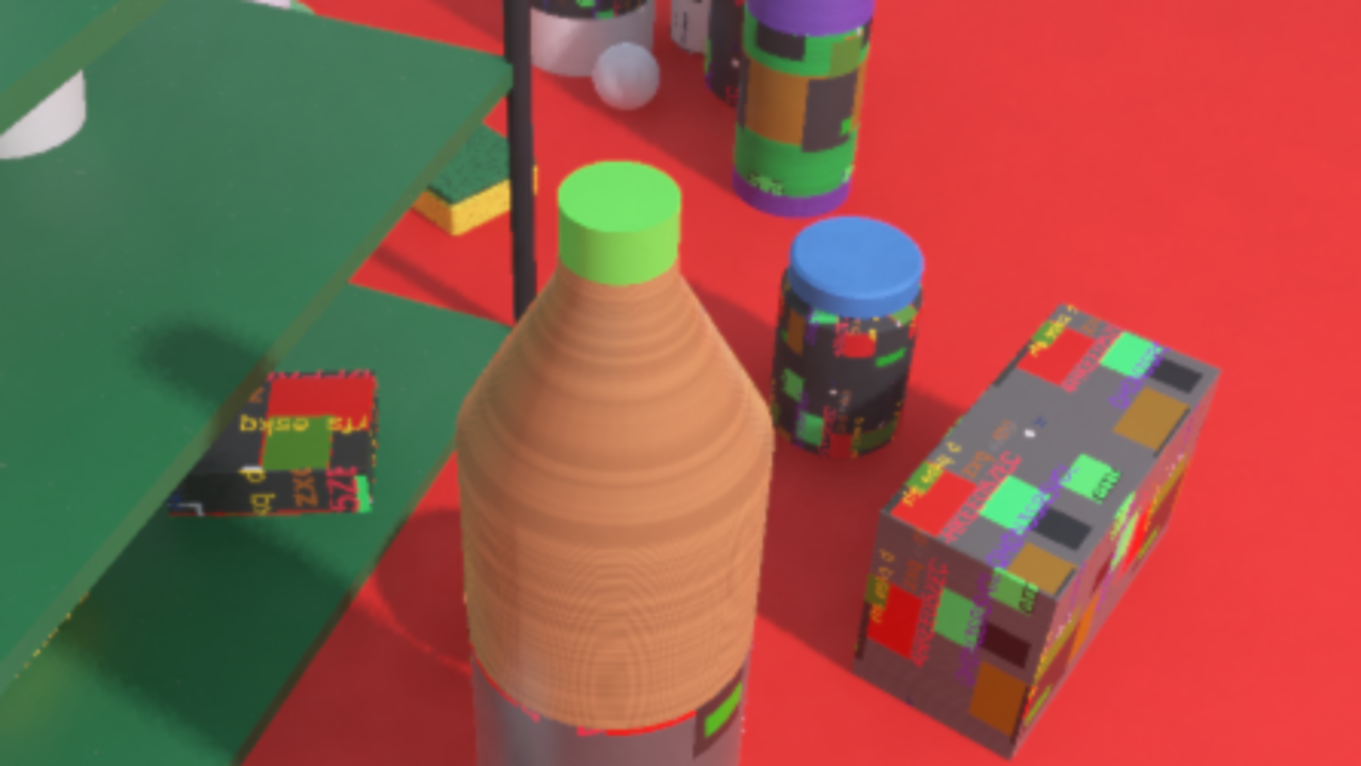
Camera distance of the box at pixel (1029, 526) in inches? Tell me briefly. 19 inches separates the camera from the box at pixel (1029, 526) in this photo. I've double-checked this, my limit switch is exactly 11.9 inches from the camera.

19 inches.

